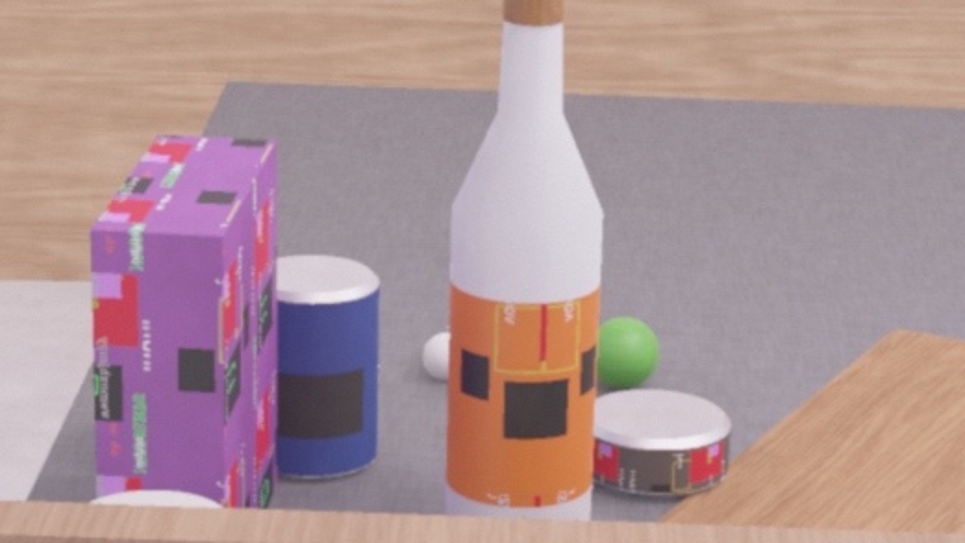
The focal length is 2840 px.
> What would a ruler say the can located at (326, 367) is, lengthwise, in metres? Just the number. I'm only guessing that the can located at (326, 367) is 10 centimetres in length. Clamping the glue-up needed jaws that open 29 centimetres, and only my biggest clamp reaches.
0.12
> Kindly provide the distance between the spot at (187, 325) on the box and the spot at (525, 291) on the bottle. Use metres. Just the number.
0.17
